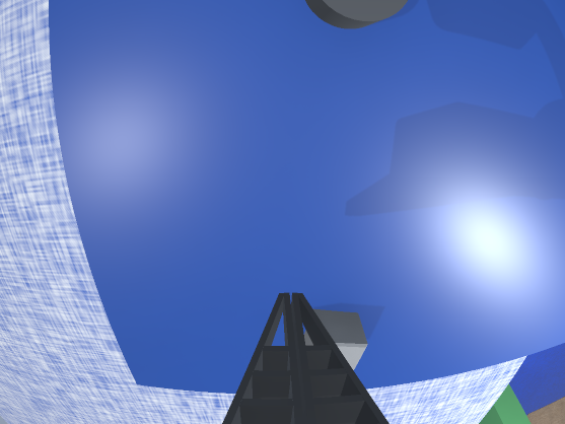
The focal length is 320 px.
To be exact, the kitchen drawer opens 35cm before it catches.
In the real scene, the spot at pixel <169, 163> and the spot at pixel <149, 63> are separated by 5cm, point to point.
